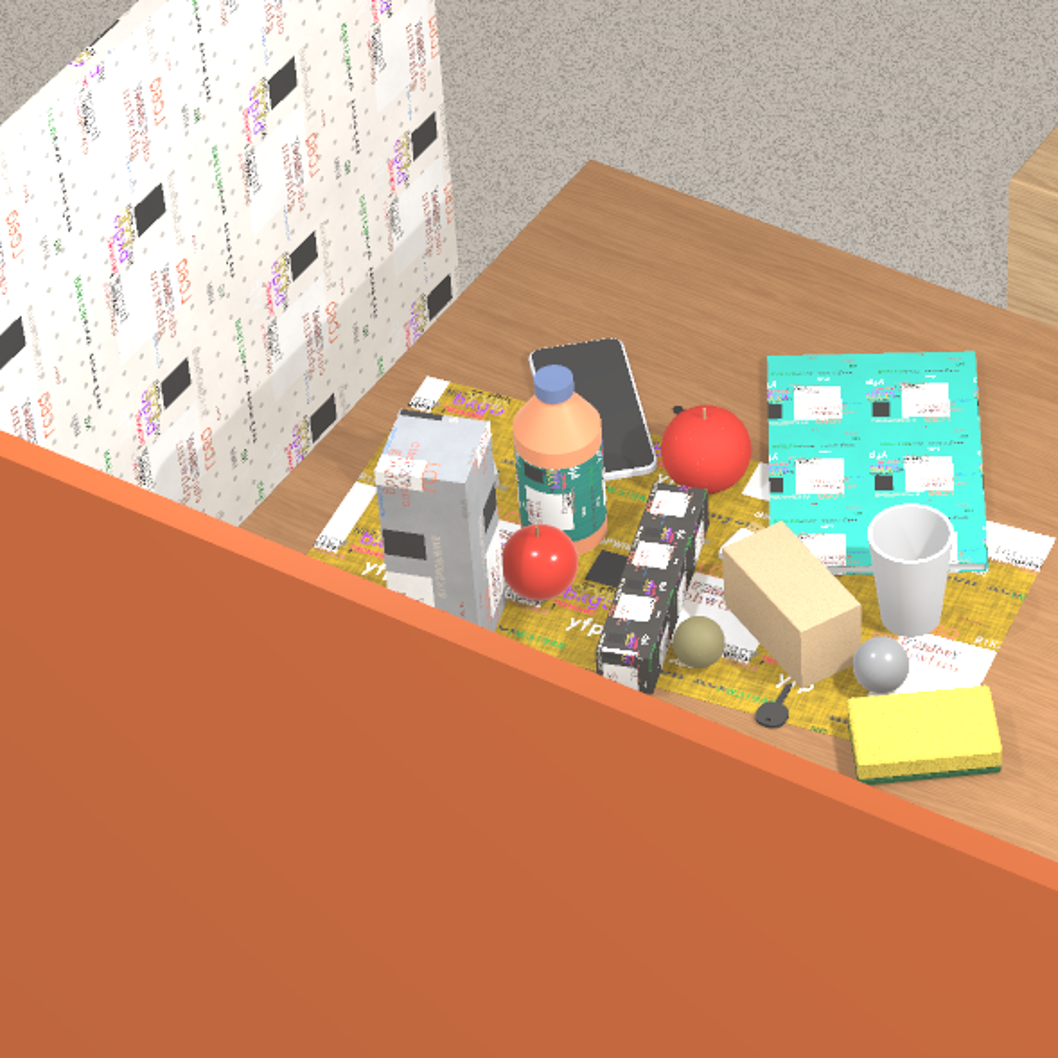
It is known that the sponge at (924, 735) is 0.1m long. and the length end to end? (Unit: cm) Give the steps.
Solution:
Real size: about 10.0 cm (as stated)
So the length is 10.0 cm.
